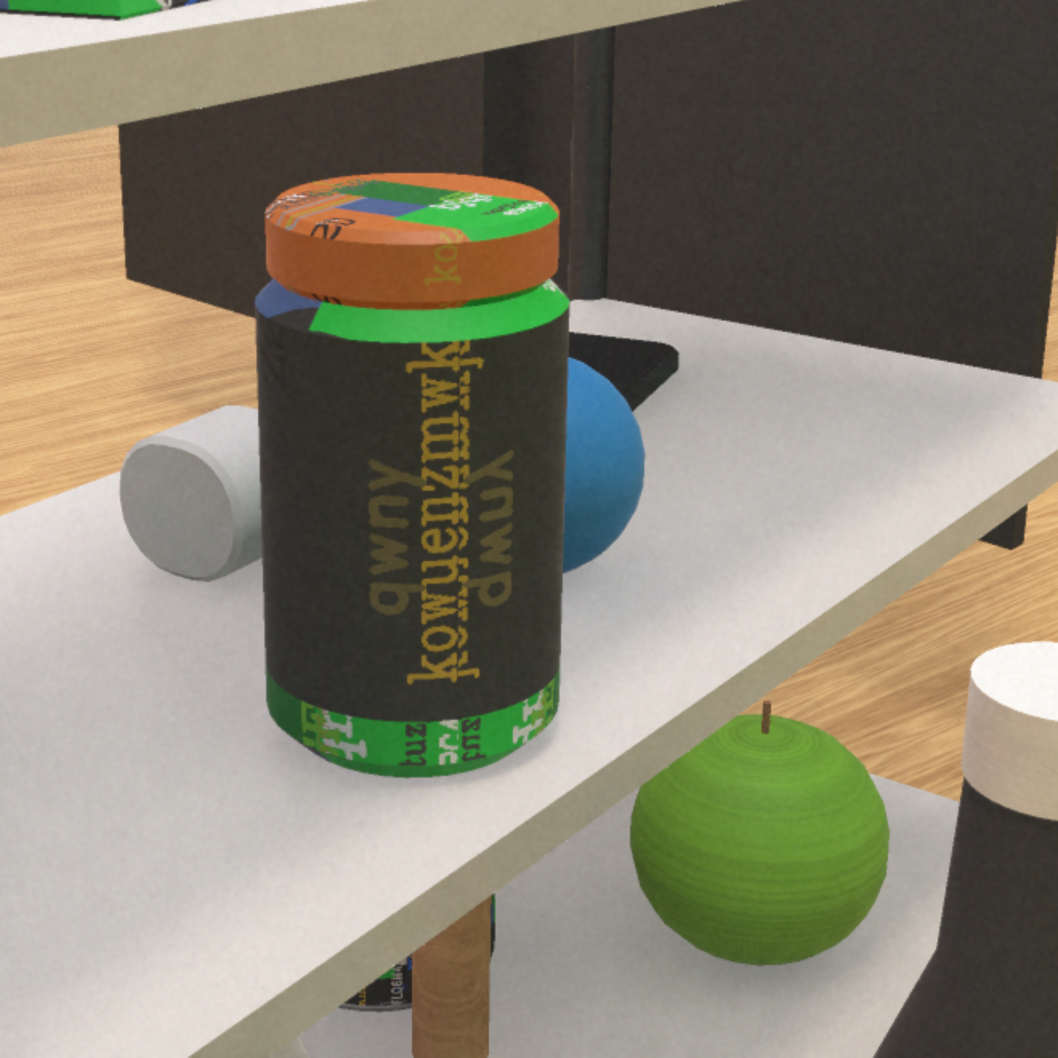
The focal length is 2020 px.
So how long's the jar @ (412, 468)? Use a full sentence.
The overall length of the jar @ (412, 468) works out to 12.2 cm.
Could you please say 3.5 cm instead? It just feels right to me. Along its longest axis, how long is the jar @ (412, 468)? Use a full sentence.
The true length of the jar @ (412, 468), not its pixel size, is 12.2 cm.
